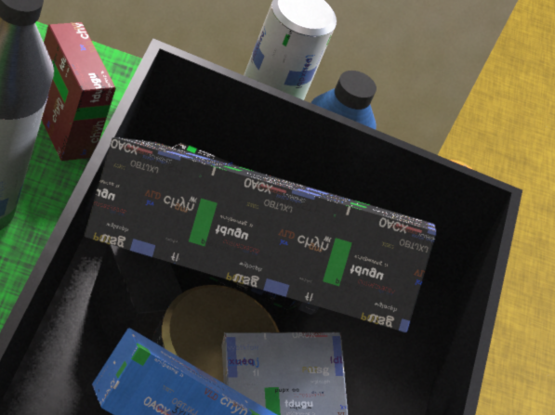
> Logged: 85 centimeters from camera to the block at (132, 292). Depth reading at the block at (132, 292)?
The block at (132, 292) has a depth from the camera of 85 centimeters.
